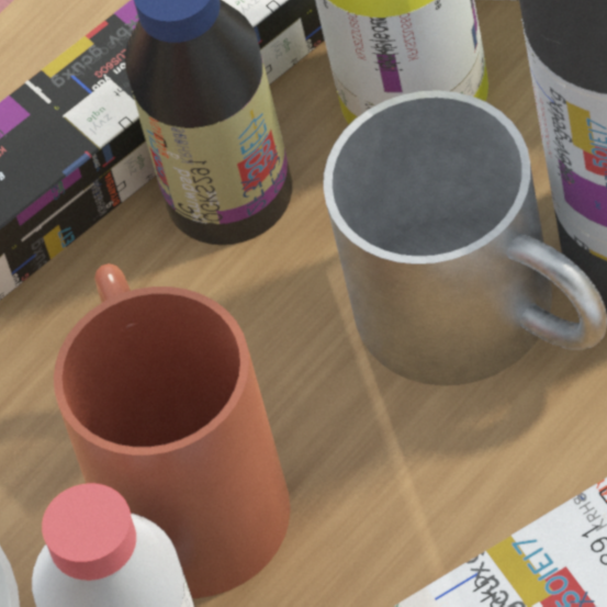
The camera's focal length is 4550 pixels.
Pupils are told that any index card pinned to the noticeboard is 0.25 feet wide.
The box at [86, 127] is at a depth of 5.6 feet.
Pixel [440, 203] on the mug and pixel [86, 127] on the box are 0.4 feet apart.
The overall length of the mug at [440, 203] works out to 0.4 feet.
